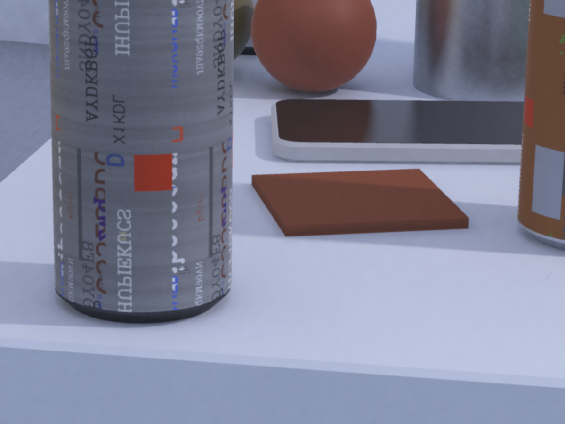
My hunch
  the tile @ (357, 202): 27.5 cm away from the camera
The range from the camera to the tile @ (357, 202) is 62.6 cm.
